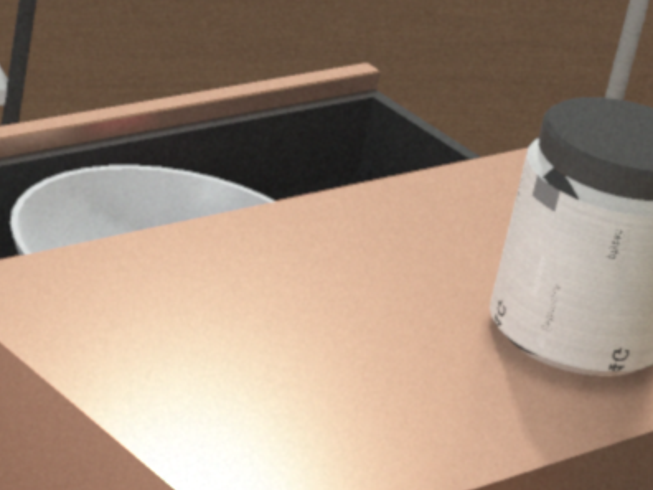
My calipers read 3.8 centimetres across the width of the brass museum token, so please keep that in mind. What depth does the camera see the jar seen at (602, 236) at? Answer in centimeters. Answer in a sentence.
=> It's 119.1 centimetres away.
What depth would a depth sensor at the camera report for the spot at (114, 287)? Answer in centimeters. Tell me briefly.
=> About 121.9 centimetres from the camera.
